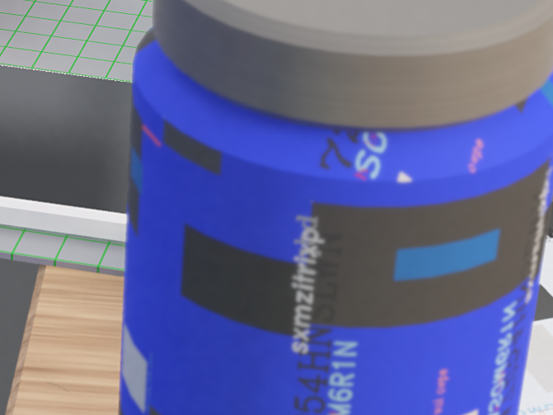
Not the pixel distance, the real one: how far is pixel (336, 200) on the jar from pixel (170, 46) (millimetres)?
34 millimeters
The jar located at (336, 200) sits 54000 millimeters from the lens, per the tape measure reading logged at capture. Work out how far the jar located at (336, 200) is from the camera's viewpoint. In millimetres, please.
About 290 millimeters, going by the photo. Is 54000 millimeters a typo?
